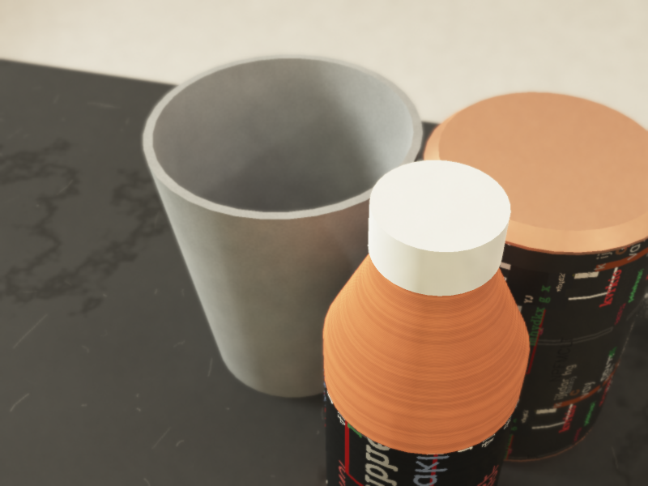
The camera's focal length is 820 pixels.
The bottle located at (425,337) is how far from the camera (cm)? 18 cm
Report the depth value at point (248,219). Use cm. 23.2 cm
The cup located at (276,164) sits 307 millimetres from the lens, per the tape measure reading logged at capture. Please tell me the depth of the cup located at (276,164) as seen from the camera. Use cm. 30.7 cm
